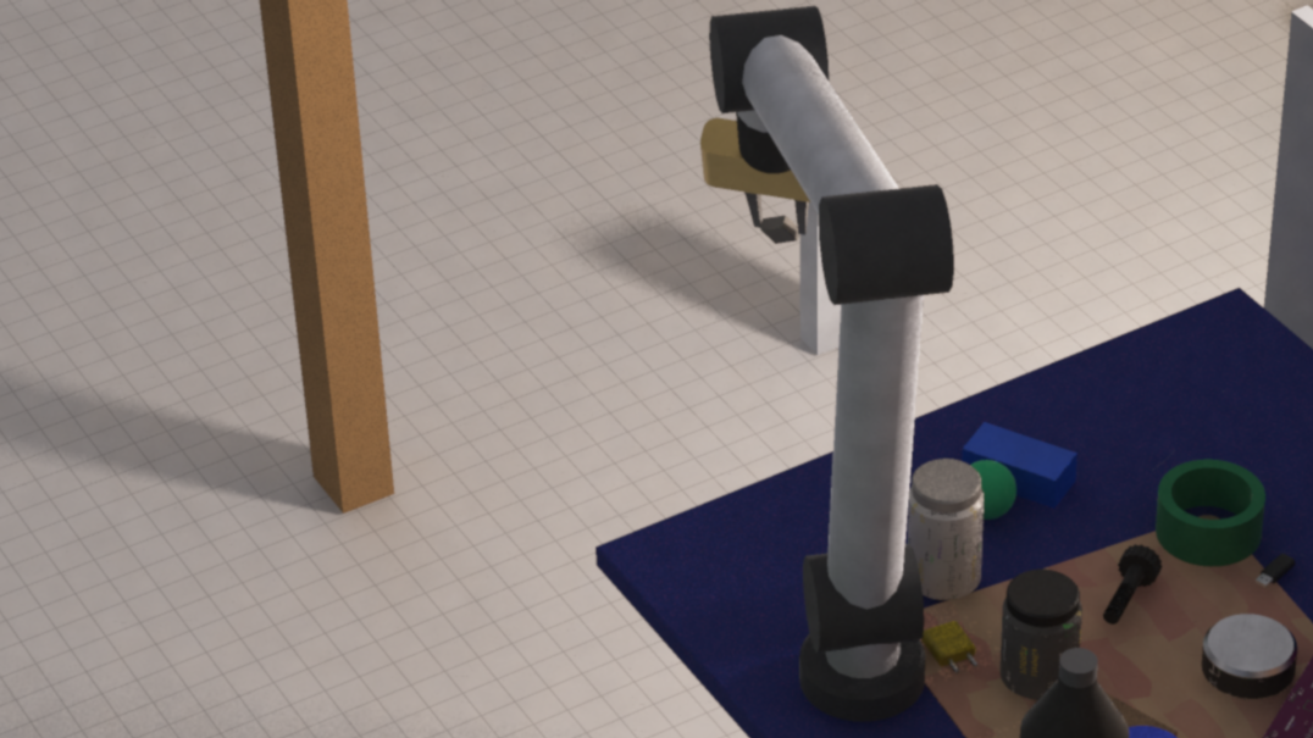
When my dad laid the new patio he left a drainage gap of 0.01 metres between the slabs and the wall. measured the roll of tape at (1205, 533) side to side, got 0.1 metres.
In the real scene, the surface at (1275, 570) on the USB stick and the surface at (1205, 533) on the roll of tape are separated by 0.08 metres, point to point.
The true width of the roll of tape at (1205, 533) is 0.1 metres.
